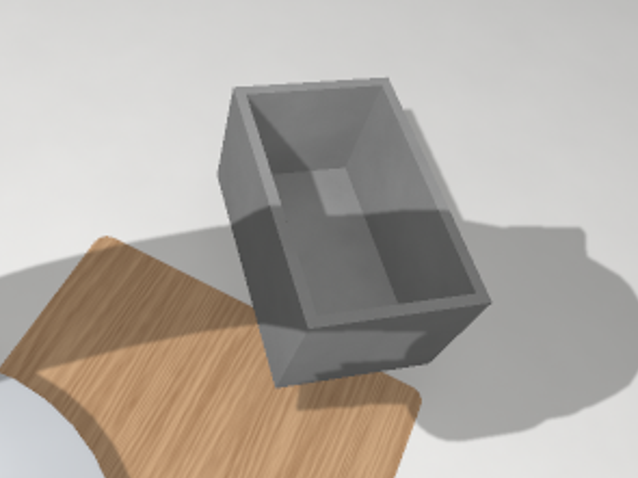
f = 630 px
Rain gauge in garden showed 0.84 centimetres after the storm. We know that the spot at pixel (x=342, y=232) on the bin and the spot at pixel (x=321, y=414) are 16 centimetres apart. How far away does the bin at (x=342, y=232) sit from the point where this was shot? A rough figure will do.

About 54 centimetres

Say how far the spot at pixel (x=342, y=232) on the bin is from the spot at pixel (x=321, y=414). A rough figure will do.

16 centimetres

